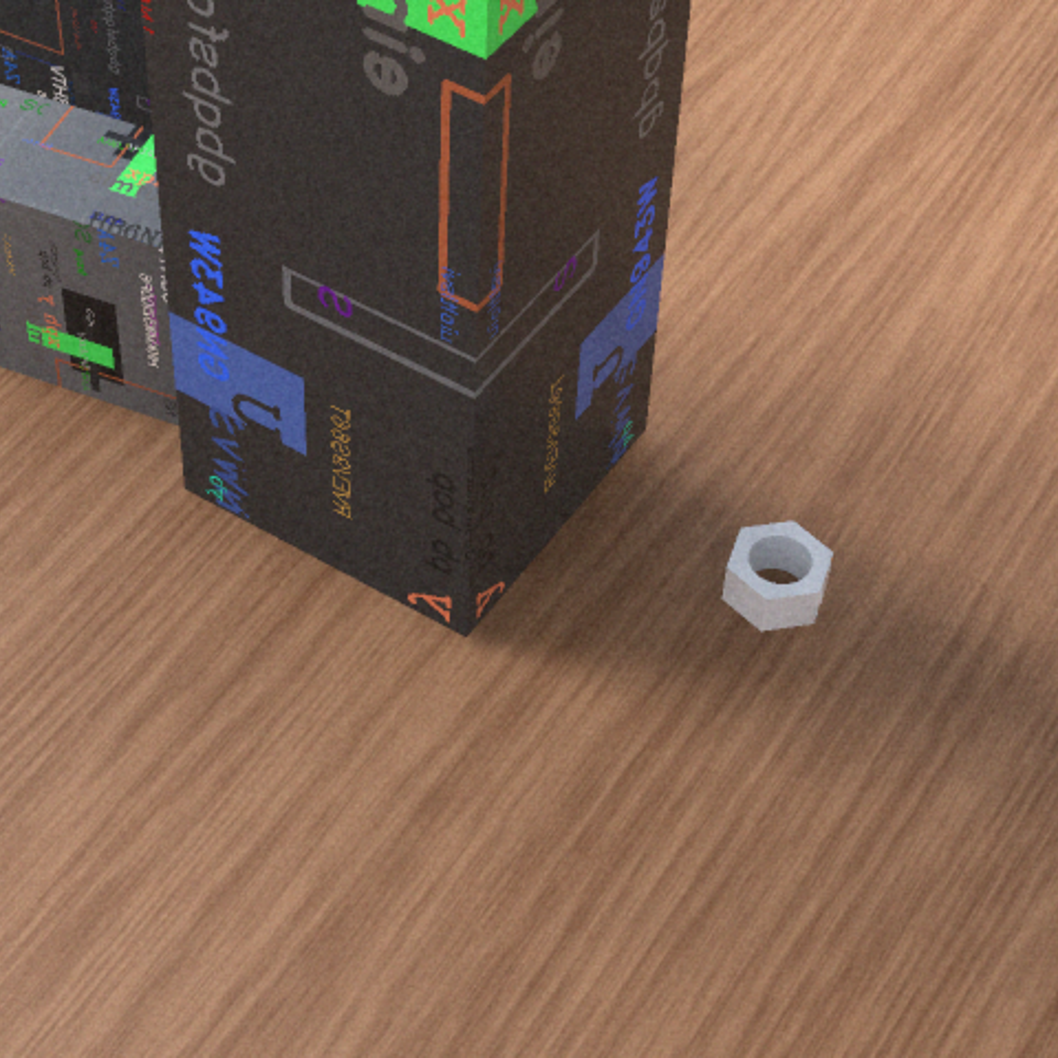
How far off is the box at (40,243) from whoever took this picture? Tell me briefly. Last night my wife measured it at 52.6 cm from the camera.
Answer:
The depth of the box at (40,243) is 52.6 cm.
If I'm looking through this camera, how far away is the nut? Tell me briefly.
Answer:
The depth of the nut is 52.6 cm.
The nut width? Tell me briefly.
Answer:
The nut measures 1.9 cm across.
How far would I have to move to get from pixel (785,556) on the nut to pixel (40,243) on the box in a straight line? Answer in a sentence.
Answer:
The straight-line distance between pixel (785,556) on the nut and pixel (40,243) on the box is 16.5 cm.
